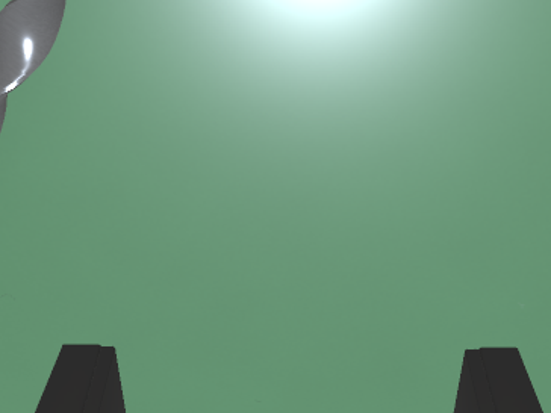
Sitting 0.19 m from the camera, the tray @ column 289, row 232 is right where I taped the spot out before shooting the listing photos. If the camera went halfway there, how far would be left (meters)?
0.095 m.
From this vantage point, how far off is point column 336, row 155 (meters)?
0.177 m.
